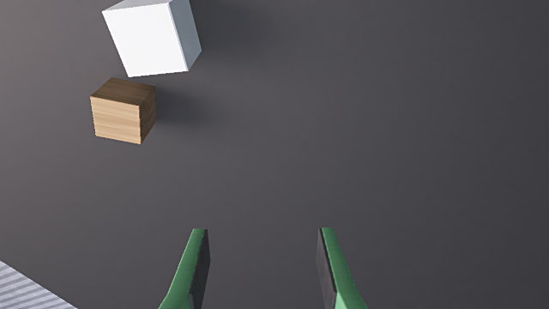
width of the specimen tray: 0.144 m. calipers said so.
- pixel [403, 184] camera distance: 0.297 m
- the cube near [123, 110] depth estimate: 0.223 m
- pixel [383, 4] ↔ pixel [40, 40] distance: 0.239 m
